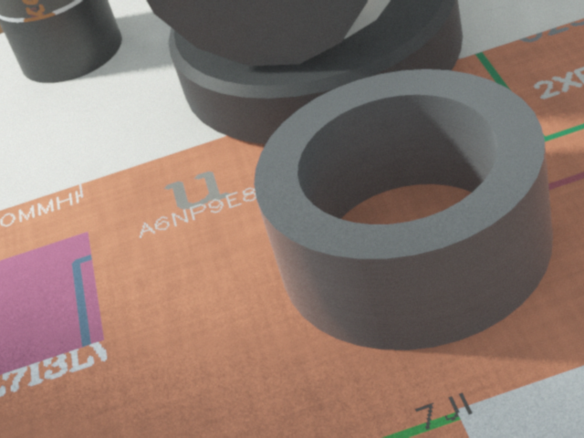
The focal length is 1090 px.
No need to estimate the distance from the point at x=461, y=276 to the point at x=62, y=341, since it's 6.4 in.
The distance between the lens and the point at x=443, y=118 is 16.6 in.
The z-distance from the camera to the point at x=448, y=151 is 17 in.
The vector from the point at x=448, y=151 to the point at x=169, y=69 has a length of 7.3 in.
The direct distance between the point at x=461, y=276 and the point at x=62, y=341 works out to 6.4 in.
